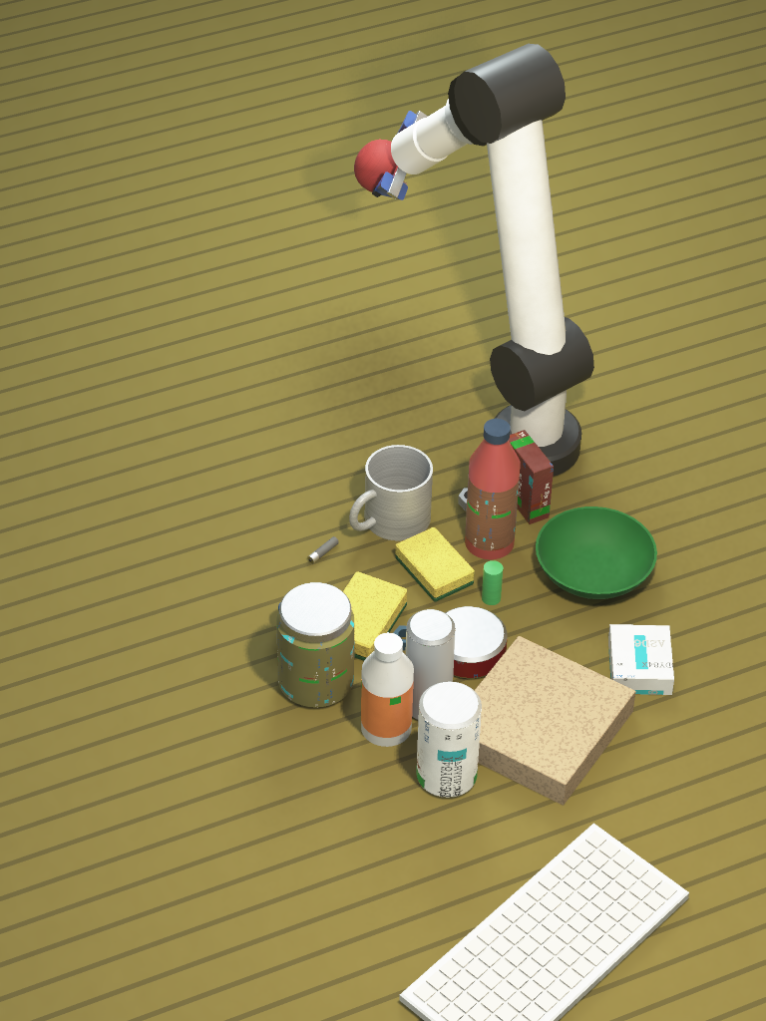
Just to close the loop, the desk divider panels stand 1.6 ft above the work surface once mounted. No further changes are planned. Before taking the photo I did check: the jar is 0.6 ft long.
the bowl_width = 0.6 ft
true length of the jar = 0.6 ft
